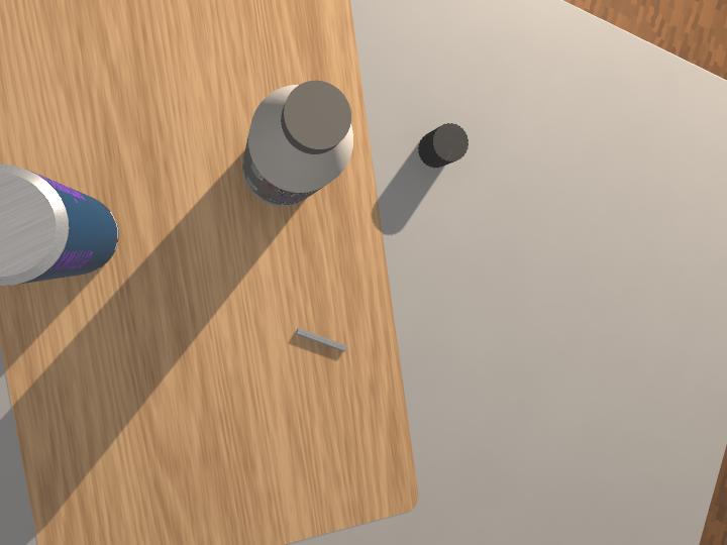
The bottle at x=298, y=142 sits 24.6 cm from the camera.
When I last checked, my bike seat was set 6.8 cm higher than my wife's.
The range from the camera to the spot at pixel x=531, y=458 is 46 cm.
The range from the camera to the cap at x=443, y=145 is 39.9 cm.
